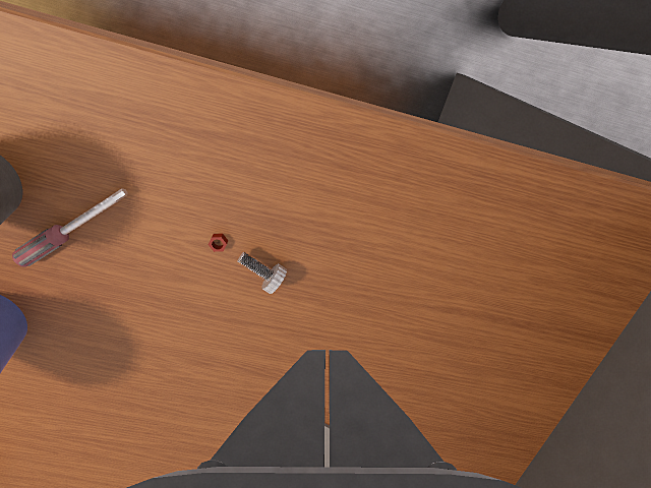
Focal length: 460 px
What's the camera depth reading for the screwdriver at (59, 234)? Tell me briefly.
About 345 millimetres from the camera.
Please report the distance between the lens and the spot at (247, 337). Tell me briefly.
407 millimetres or so.
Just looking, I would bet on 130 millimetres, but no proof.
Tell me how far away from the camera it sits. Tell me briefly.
407 millimetres from the camera.
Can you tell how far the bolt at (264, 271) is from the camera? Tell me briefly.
It's about 359 millimetres away.
